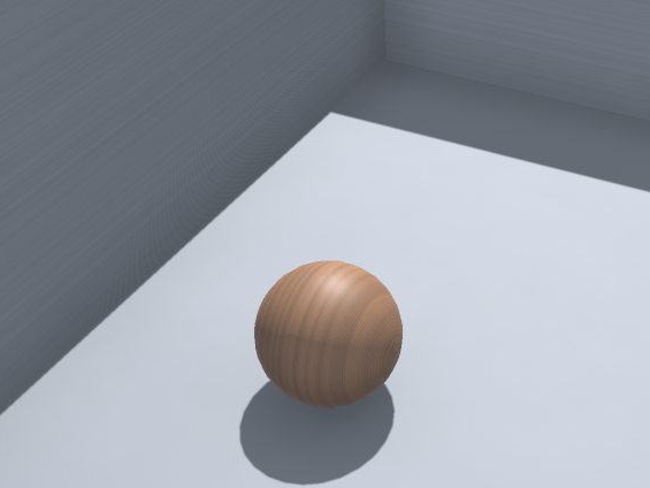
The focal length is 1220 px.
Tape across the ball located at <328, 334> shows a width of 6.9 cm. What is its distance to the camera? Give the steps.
Real size = 6.9 cm (your figure)
Edges: (262, 367), (394, 301)
Size in pixels = √((394 - 262)² + (367 - 301)²) = 148 px
Distance from the camera = focal length · real size / size in pixels = 1220 · 6.9 / 148 = 56.9 cm
